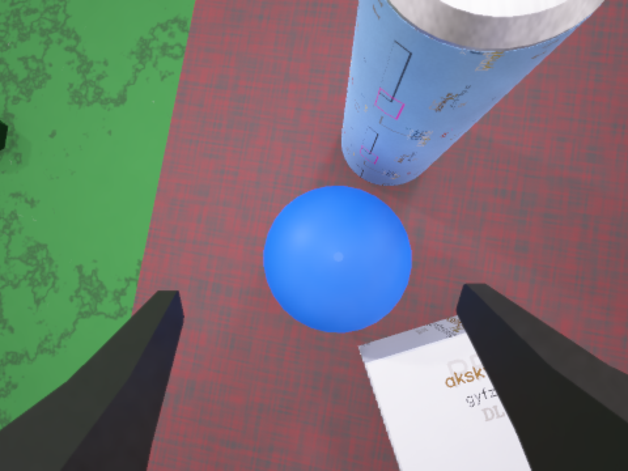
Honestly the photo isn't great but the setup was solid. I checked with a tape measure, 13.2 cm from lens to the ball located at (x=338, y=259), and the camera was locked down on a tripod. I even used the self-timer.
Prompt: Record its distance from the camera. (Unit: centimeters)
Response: 13.2

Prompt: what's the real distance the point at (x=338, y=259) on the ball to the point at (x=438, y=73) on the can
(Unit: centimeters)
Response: 7

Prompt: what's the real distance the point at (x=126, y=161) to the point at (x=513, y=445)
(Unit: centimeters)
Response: 25.1

